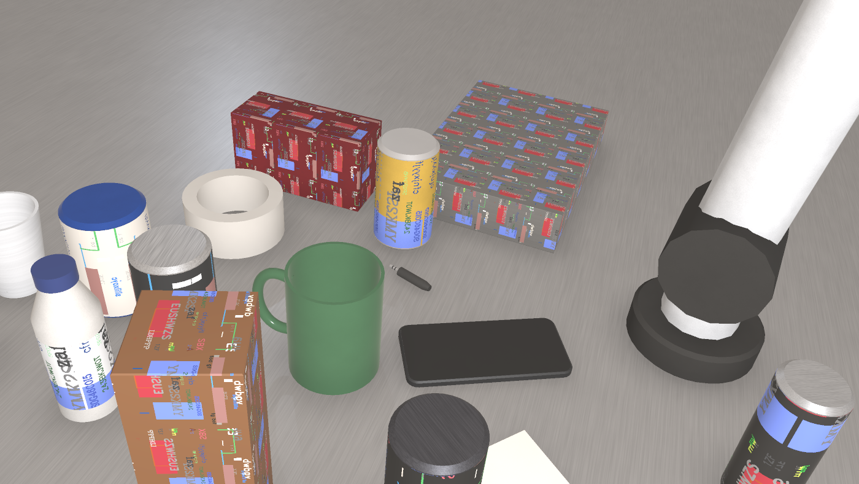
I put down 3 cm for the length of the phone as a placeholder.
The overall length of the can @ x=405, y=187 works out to 13 cm.
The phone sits 69 cm from the camera.
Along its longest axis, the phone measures 16 cm.
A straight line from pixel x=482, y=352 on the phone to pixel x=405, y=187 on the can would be 19 cm long.
